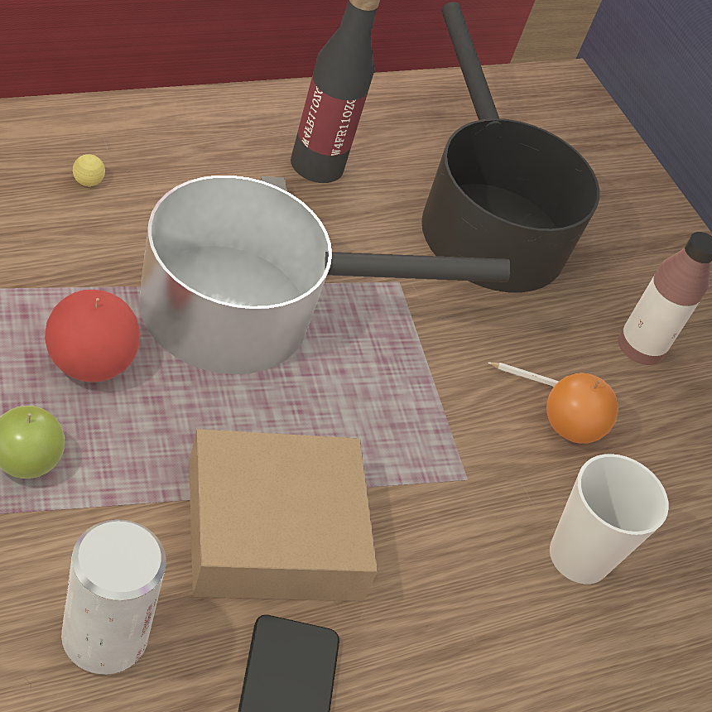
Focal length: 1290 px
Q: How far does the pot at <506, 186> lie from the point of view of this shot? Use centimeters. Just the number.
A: 146.5
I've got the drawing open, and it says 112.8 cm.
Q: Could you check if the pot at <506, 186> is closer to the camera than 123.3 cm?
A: yes
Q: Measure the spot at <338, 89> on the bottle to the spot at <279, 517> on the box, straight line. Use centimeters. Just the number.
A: 36.8
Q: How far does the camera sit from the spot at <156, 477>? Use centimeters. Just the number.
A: 85.6
